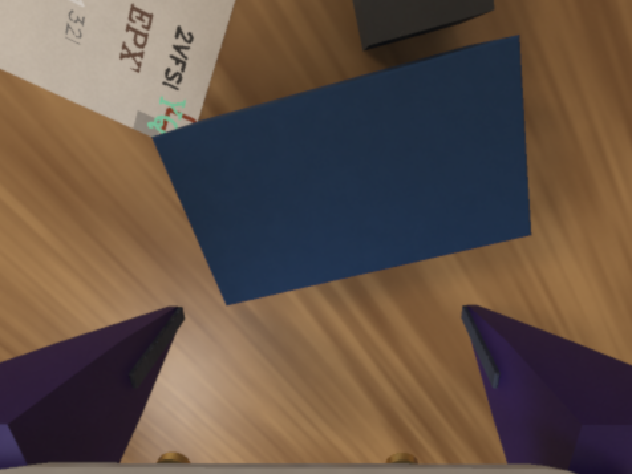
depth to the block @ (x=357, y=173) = 9.3 centimetres
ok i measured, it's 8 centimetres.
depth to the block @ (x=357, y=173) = 8 centimetres
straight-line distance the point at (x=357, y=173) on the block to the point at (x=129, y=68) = 6.6 centimetres
